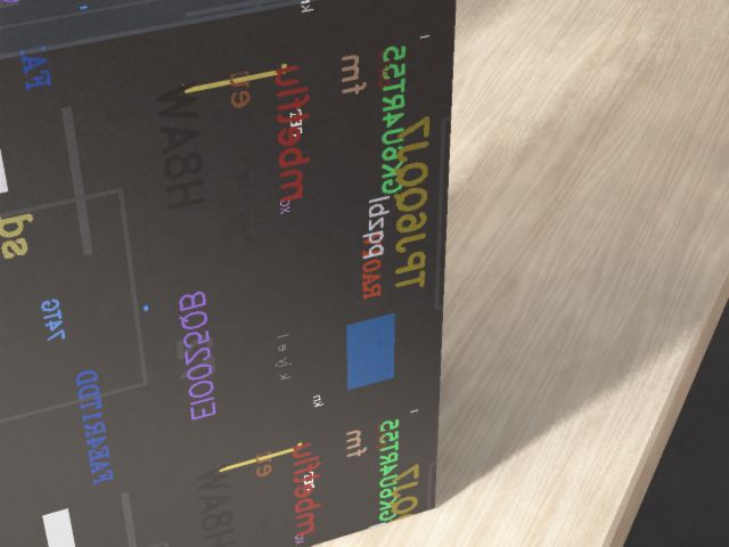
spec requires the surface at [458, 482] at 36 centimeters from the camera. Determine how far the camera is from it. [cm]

49 centimeters

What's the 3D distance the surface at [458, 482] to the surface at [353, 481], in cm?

5 centimeters

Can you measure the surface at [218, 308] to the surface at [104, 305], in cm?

3 centimeters

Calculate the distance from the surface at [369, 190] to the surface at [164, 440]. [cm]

10 centimeters

